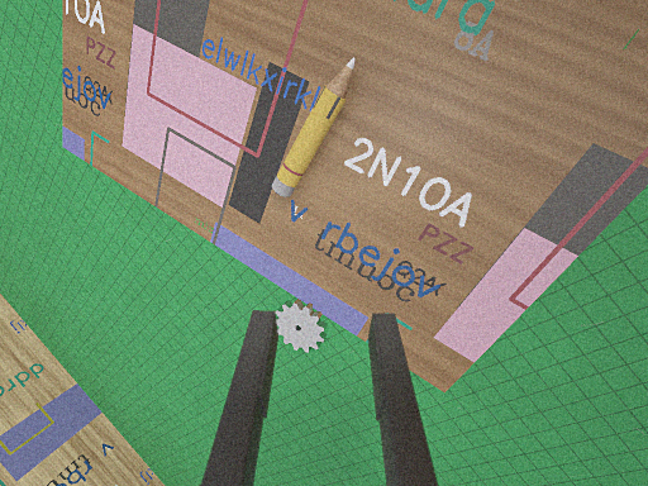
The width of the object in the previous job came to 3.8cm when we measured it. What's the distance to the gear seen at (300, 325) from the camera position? 27cm.
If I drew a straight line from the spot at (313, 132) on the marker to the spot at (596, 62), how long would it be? 15cm.
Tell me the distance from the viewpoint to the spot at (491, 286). 20.7cm.
